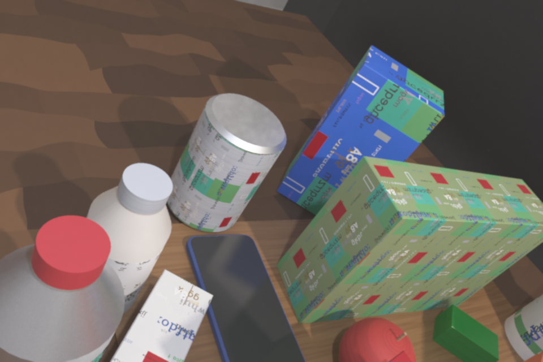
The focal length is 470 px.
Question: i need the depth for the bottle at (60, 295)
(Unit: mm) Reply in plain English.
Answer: The camera is 200 millimetres from the bottle at (60, 295).

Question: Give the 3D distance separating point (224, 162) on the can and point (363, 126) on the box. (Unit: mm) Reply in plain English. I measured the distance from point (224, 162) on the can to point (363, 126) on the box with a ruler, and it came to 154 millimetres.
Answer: Straight line: 154 millimetres.

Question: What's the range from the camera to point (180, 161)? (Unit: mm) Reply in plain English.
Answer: It's 413 millimetres away.

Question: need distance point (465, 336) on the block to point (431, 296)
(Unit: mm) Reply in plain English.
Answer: It comes to 48 millimetres.

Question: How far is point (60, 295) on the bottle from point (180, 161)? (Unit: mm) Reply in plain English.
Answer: It comes to 223 millimetres.

